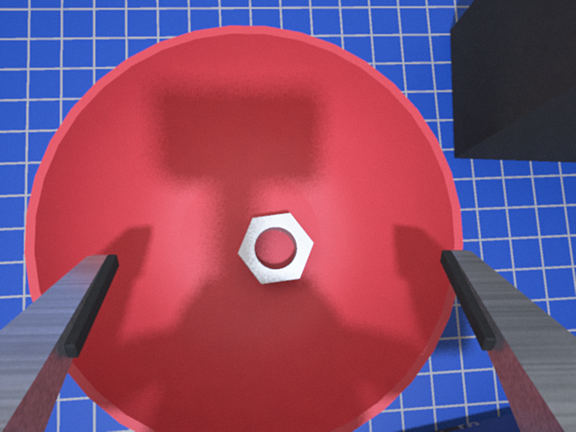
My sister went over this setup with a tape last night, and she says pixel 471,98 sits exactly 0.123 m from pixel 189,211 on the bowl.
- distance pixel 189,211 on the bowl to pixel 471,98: 0.123 m
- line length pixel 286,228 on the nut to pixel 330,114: 0.048 m
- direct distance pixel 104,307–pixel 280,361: 0.067 m
